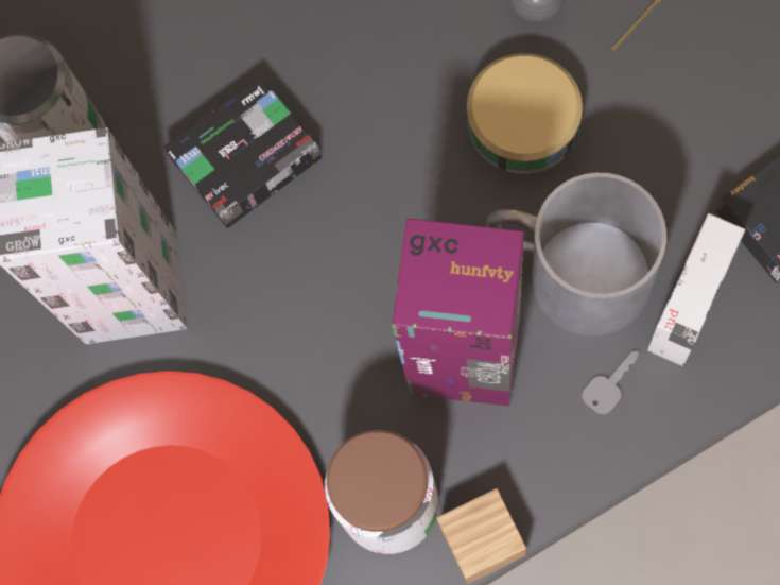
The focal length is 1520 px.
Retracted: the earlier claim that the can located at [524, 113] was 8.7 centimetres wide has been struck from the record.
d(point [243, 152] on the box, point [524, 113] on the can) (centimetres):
20.8
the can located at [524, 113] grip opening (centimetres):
8.3
